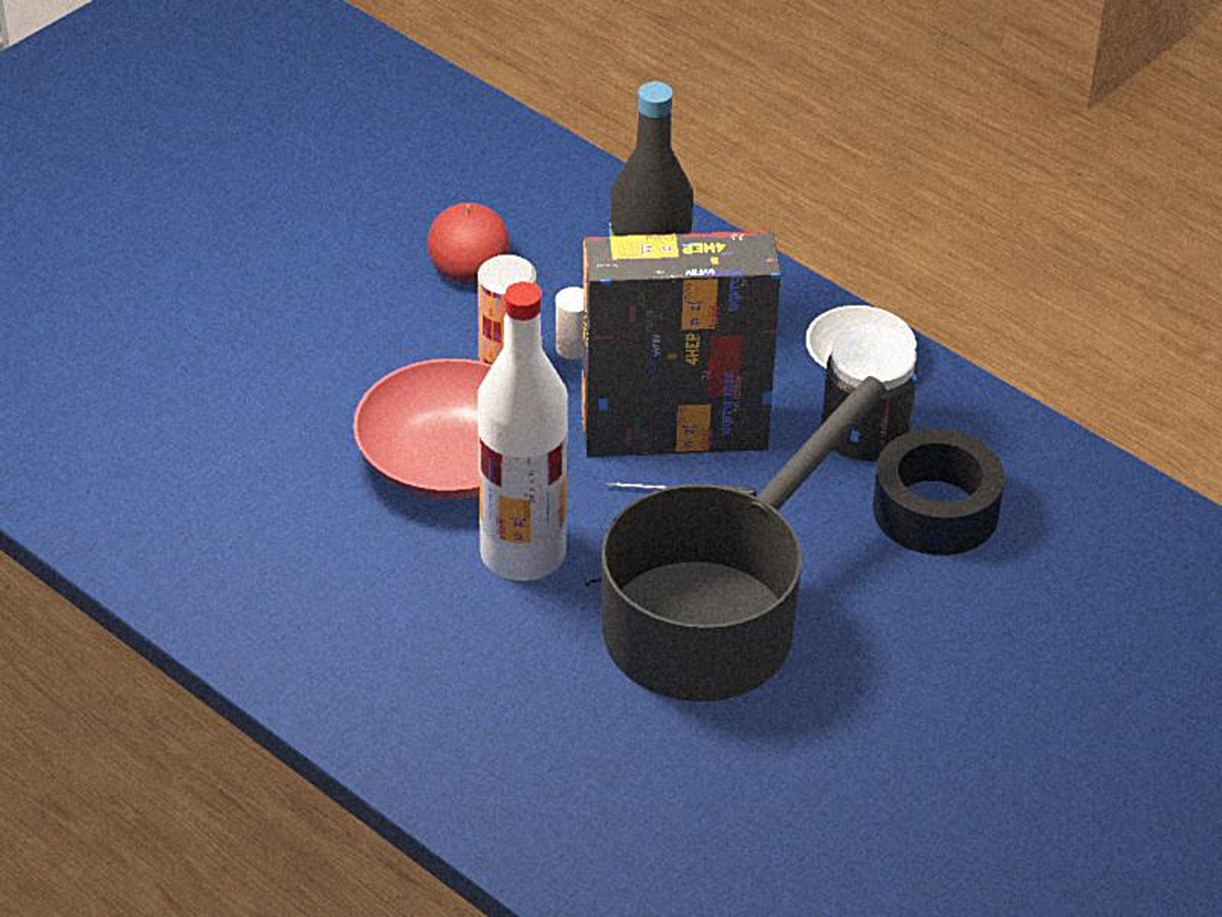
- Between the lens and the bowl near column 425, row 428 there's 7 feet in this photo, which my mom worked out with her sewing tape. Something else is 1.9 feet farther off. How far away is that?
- 8.9 feet
